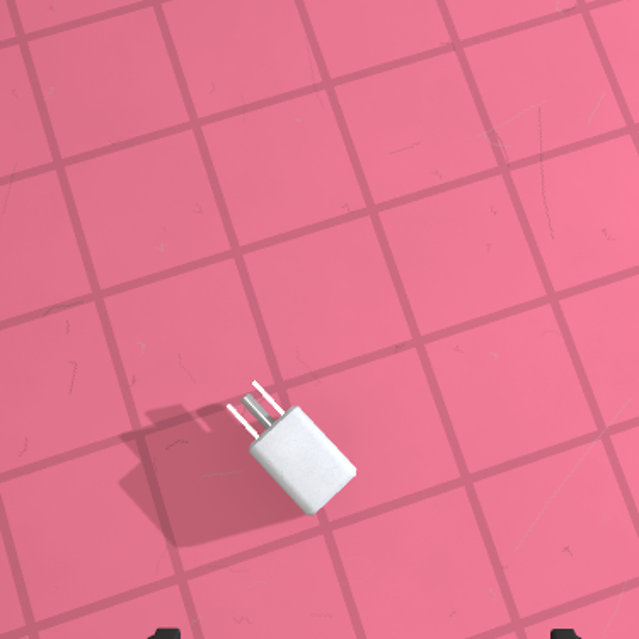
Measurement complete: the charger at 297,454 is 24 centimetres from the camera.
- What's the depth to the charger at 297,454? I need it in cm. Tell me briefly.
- 24 centimetres, going by the figure you gave.
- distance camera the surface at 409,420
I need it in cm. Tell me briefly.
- 26.4 centimetres from the camera.
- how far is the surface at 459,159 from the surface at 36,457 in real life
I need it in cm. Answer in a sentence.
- It comes to 18 centimetres.
